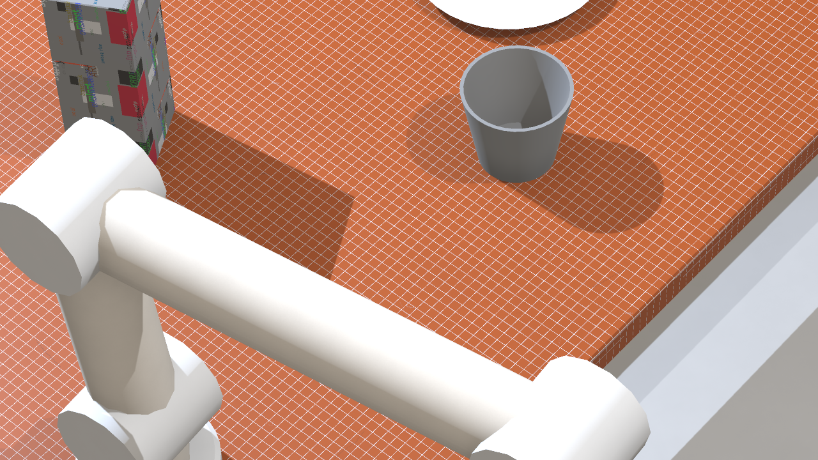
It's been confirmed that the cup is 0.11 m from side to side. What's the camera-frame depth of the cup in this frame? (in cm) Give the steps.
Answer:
Real span = 11.0 cm (as stated)
Opposite edges: (469, 127), (571, 97)
Span in pixels = √((571 - 469)² + (127 - 97)²) = 106 px
Focal length ≈ 3010 px
Distance from the camera = focal length · real span / span in pixels = 3010 · 11.0 / 106 = 312.4 cm
